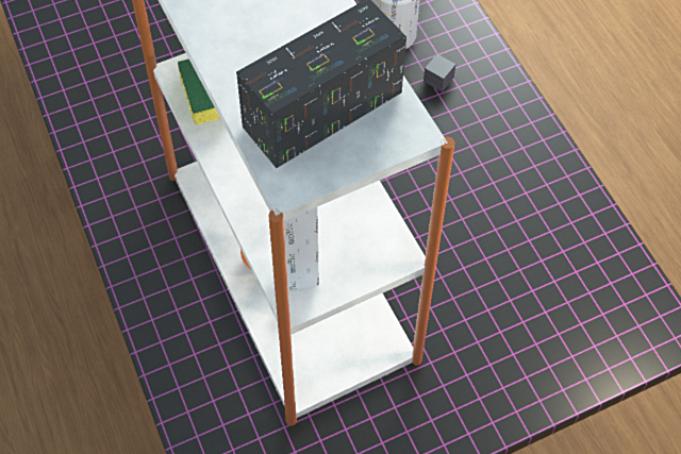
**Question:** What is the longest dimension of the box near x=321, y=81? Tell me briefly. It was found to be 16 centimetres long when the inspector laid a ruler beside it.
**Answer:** 16 centimetres end to end.

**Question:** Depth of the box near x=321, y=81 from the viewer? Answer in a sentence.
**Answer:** The camera is 95.6 centimetres from the box near x=321, y=81.

